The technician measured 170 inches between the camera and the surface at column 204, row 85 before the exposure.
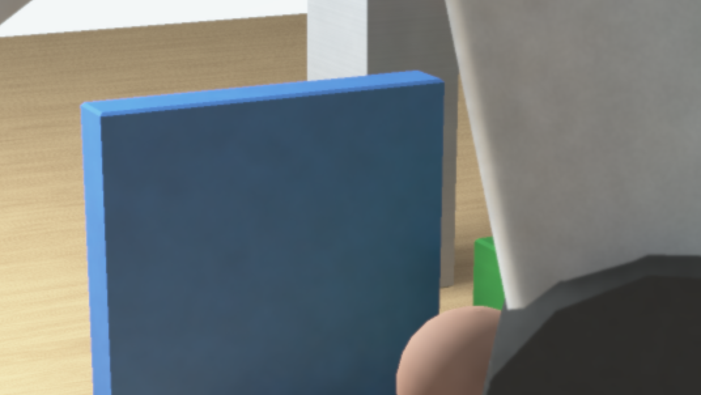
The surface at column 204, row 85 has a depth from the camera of 170 inches.
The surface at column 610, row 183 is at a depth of 12 inches.
